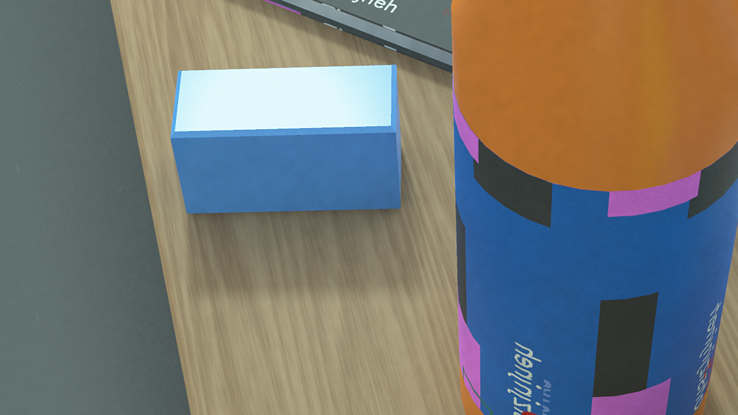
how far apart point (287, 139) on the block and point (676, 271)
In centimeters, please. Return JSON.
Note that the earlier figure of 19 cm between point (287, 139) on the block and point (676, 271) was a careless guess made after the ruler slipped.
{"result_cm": 14.2}
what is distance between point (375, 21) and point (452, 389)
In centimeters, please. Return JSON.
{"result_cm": 13.4}
